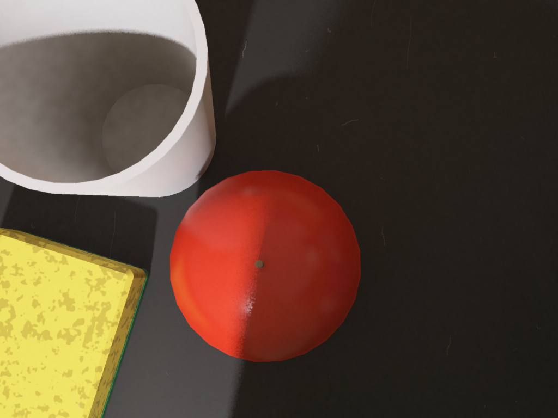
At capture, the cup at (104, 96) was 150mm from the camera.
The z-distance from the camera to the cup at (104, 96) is 150mm.
